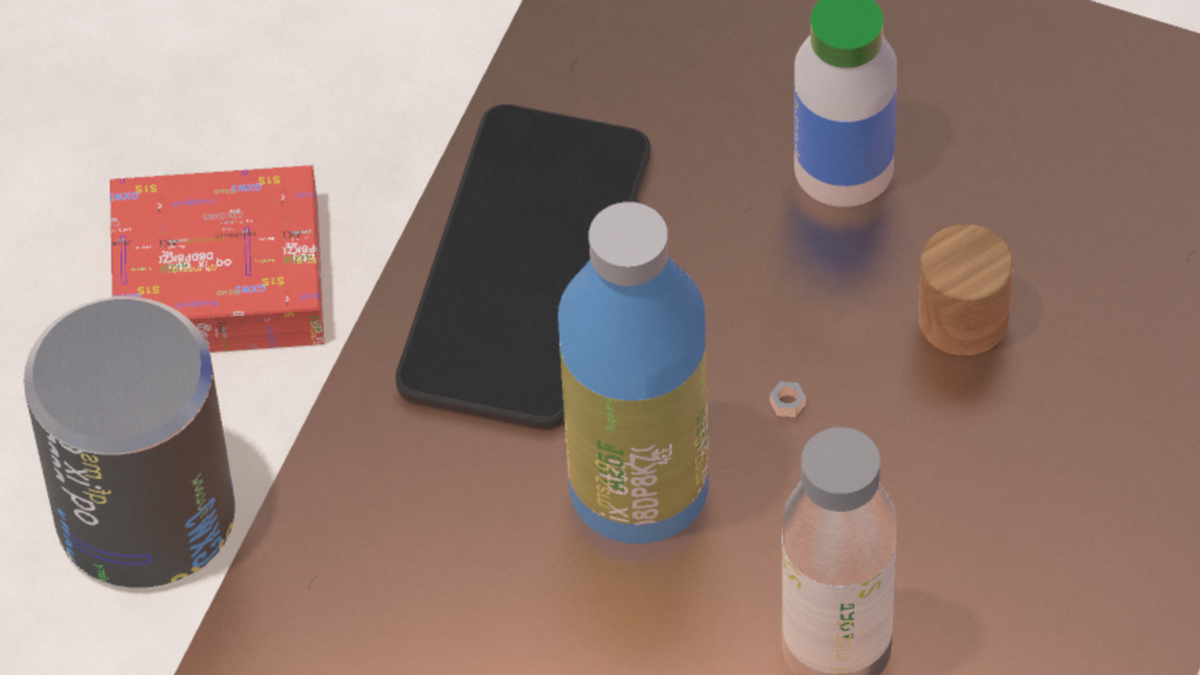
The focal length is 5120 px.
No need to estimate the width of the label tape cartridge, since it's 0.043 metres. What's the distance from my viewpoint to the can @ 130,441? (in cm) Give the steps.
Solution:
Actual size: about 7.3 cm
Endpoints: (40, 458), (222, 427)
Size in pixels = sqrt((222 - 40)^2 + (458 - 427)^2) = 185 px
Depth = focal length * actual size / size in pixels = 5120 * 7.3 / 185 = 202.0 cm
